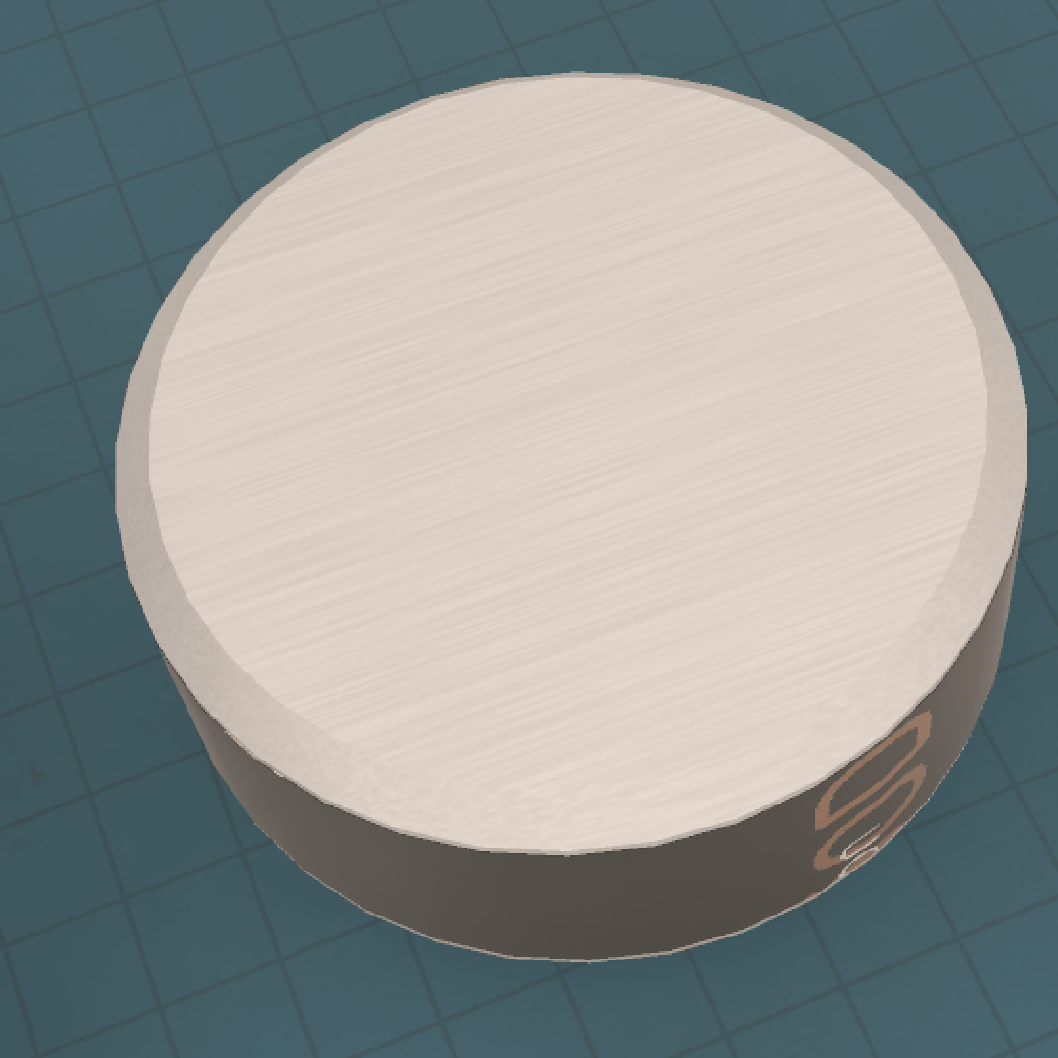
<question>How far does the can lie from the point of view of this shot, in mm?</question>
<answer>Around 232 millimeters</answer>
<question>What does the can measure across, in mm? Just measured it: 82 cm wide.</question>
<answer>That 82 cm doesn't fit this picture. I'd estimate 82 millimeters.</answer>
